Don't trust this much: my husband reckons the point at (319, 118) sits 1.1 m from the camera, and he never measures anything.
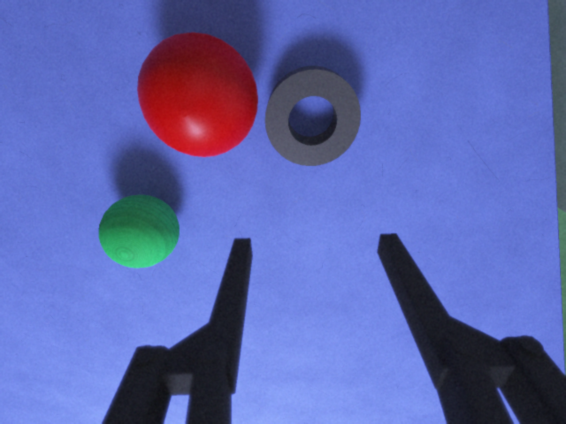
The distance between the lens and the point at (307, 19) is 0.18 m.
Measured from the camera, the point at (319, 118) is 0.211 m away.
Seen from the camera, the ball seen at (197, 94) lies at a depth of 0.142 m.
